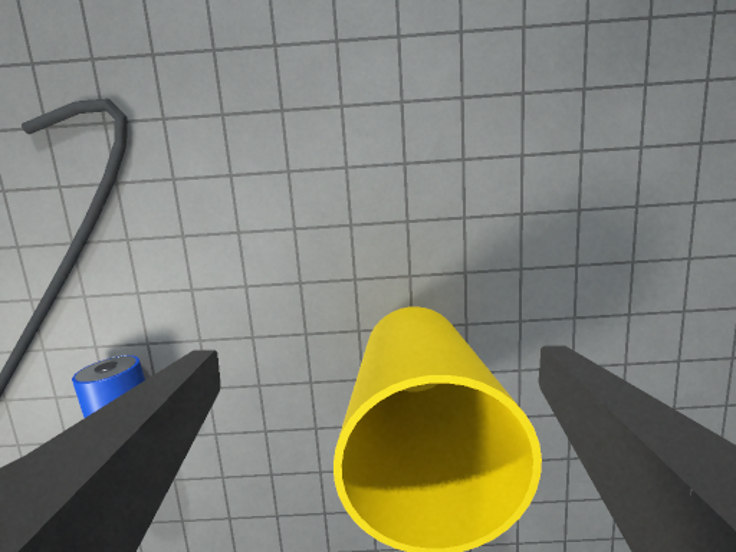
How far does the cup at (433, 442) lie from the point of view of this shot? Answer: Roughly 24 centimetres.
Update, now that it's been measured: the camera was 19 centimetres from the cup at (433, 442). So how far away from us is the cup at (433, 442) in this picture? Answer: No need to estimate: it's 19 centimetres.
